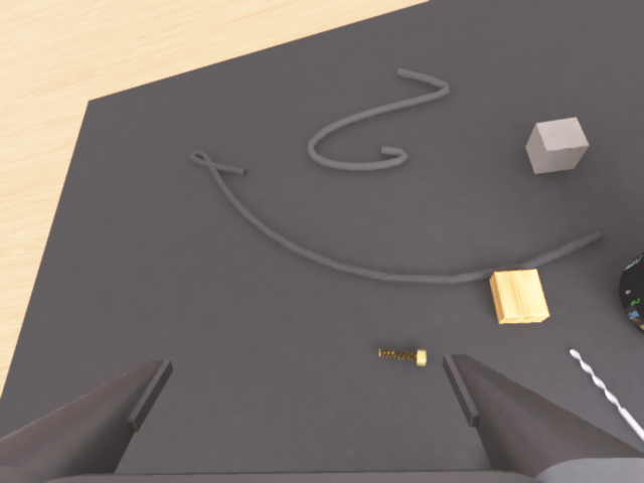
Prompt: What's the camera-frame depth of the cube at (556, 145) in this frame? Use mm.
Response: 226

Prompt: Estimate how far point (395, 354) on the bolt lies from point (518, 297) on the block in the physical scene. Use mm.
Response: 78

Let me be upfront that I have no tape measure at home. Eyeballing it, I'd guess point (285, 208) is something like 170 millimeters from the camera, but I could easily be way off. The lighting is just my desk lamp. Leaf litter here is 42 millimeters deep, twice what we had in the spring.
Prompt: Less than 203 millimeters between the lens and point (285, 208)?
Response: No.

